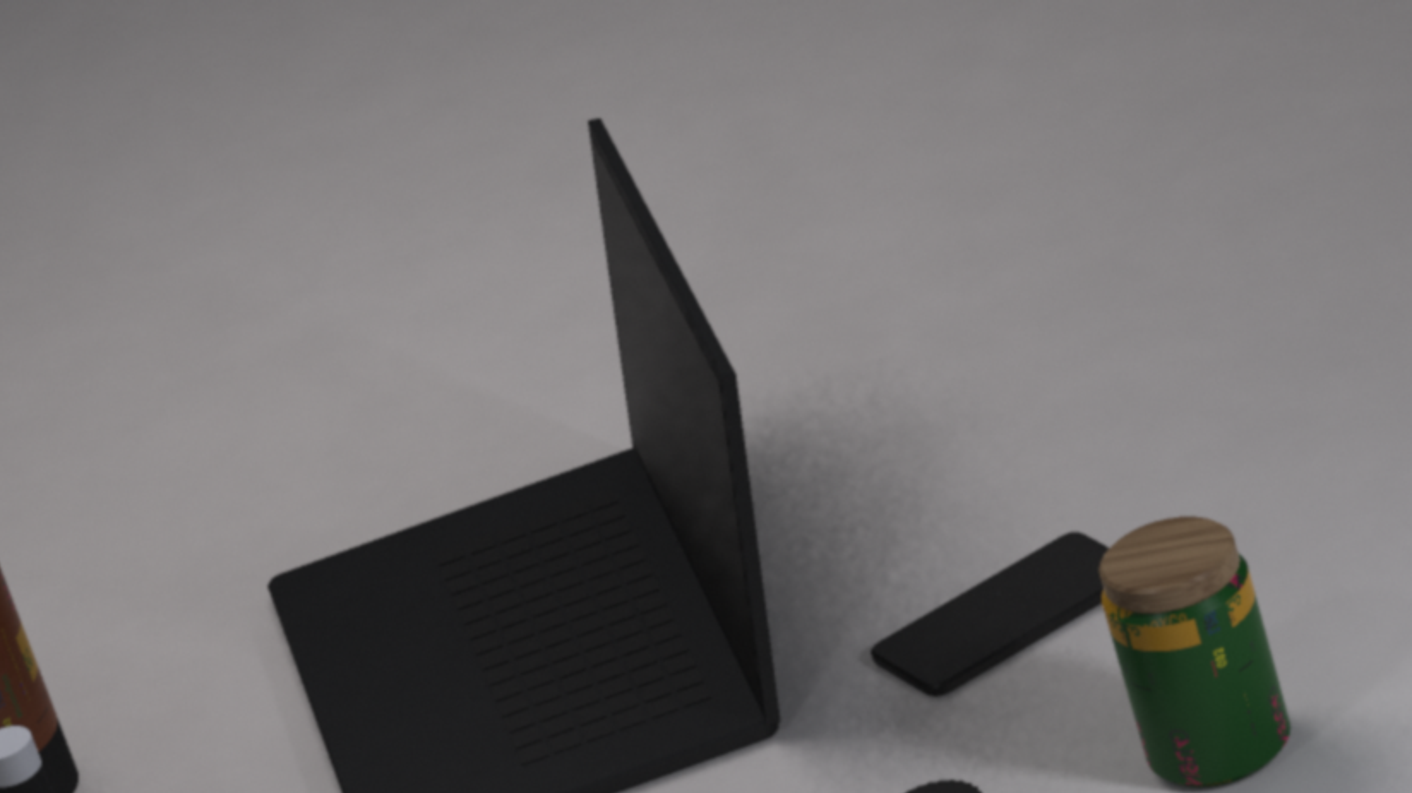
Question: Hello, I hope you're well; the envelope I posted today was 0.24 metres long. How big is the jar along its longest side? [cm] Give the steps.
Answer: Depth ≈ 350.8 cm
Endpoints: (1156, 521), (1230, 781)
Size in the image = √((1230 - 1156)² + (781 - 521)²) = 270 px
Focal length ≈ 6730 px
Real size = depth × size in the image / focal length = 350.8 × 270 / 6730 = 14.1 cm
